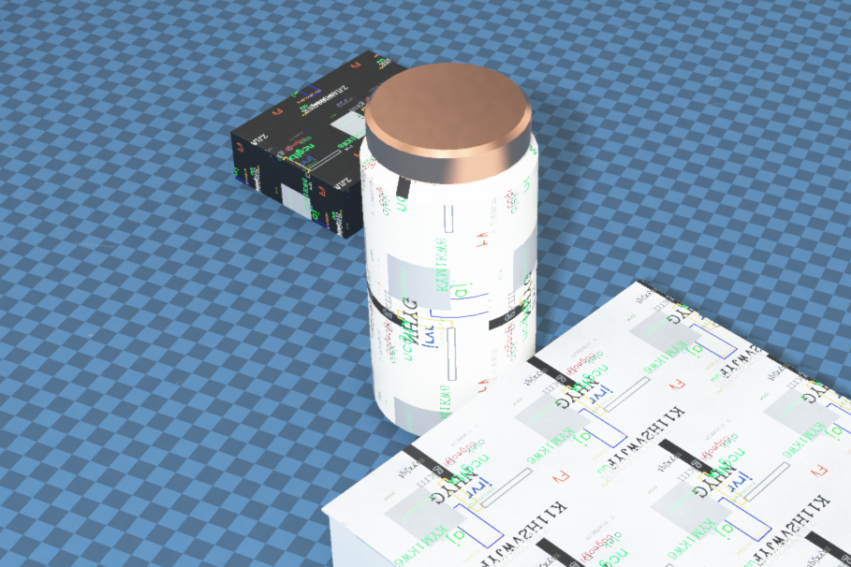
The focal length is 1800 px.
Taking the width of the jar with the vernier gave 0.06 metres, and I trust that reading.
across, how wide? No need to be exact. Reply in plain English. You said it's 0.06 metres.
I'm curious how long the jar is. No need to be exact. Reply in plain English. It's 0.12 metres long.
